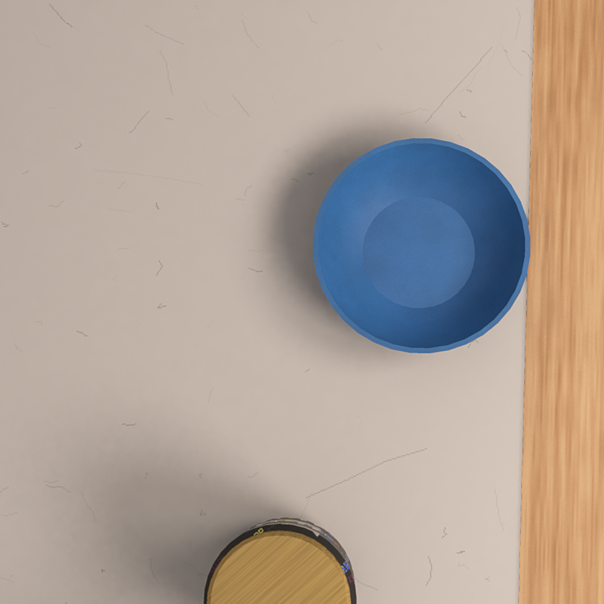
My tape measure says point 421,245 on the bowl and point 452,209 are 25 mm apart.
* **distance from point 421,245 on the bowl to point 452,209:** 25 mm
